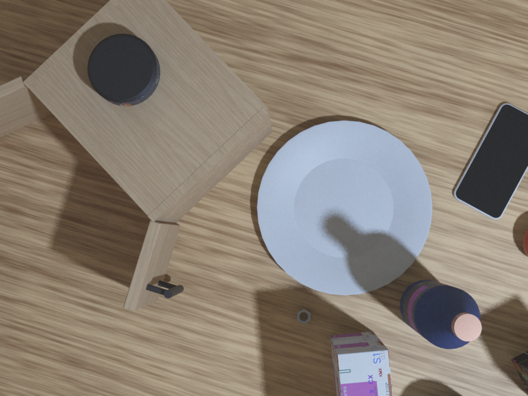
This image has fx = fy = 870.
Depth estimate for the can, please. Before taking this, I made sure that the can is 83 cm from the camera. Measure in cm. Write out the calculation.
Depth = 83.0 cm (your figure)
There's nothing to calculate: the depth is 83.0 cm.
